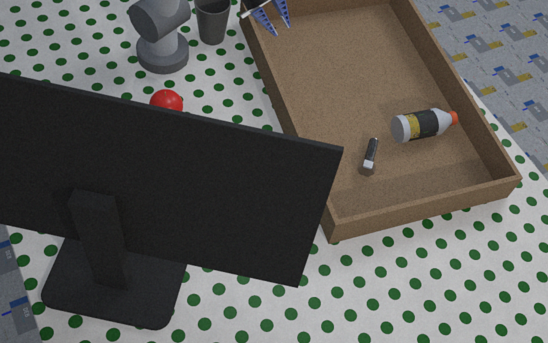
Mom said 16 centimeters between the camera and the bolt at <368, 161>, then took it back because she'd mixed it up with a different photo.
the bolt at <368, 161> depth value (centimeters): 121
